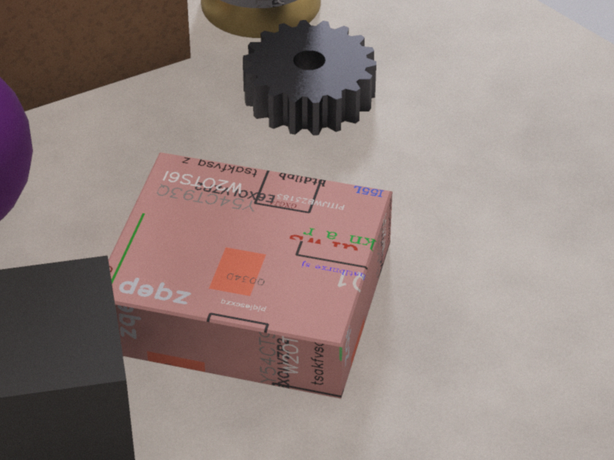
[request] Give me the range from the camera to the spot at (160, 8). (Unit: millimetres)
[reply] about 664 mm
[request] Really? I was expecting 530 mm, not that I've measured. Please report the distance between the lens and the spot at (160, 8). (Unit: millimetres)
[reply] about 664 mm
